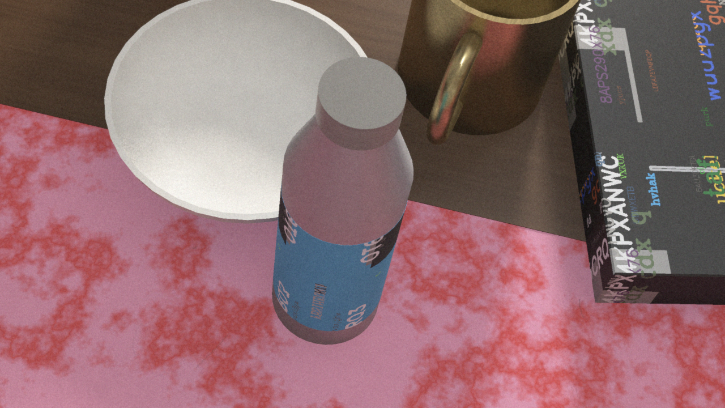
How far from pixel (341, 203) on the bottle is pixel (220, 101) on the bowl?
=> Roughly 0.174 meters.
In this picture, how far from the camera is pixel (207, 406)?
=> Roughly 0.488 meters.
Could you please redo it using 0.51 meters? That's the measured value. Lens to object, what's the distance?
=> 0.51 meters.
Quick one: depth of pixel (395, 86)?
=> Roughly 0.405 meters.
